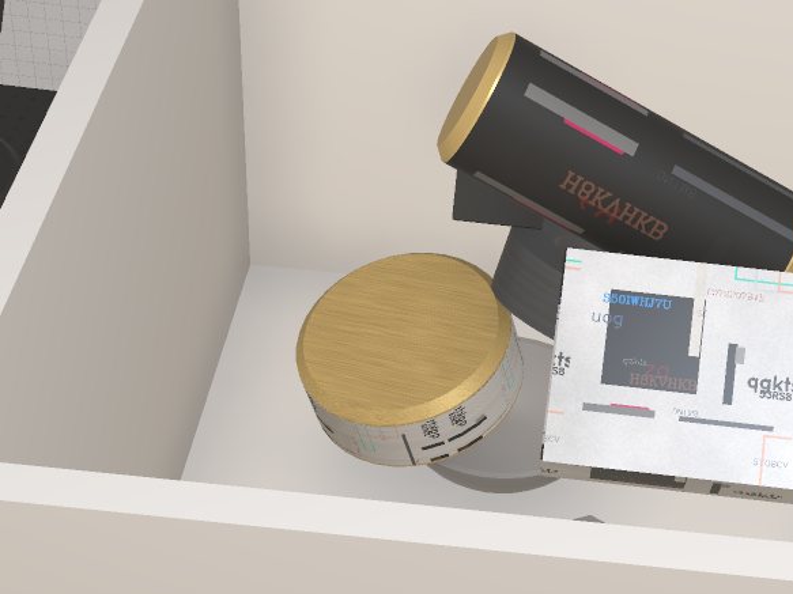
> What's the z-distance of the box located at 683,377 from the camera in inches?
about 29.8 inches
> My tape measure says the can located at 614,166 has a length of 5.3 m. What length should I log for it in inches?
I think there's been a mix-up: it looks like 5.3 inches, not 5.3 m.
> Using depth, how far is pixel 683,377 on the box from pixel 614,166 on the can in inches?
about 3.2 inches
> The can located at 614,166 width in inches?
about 2 inches
